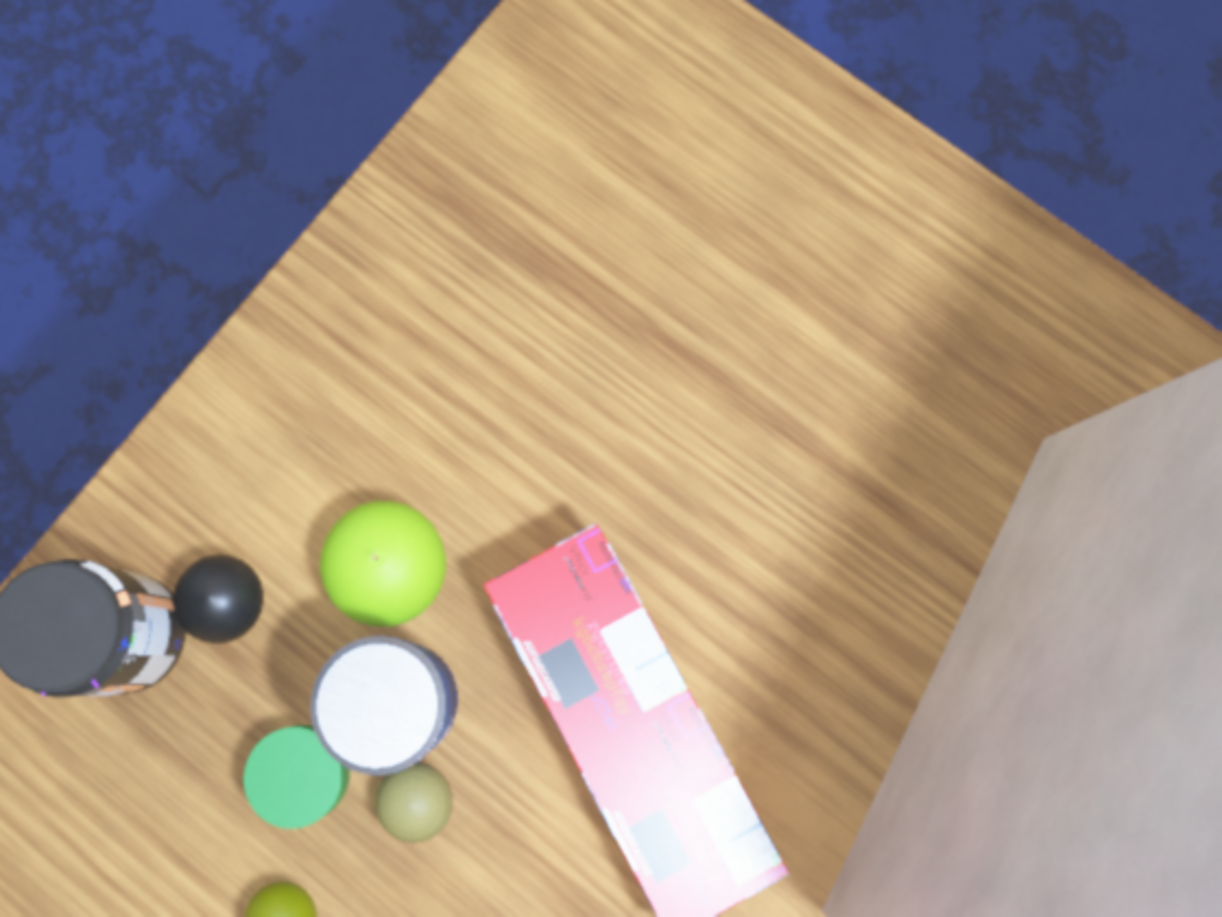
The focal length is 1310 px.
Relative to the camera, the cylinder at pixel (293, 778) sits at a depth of 71 cm.
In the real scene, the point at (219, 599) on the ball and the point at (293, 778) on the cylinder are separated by 11 cm, point to point.
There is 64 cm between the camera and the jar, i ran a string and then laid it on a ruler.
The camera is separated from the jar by 64 cm.
